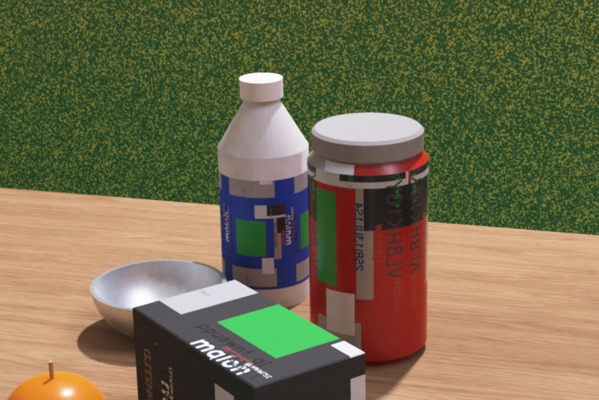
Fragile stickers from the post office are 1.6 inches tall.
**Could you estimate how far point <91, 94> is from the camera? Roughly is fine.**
Maybe 58 inches.

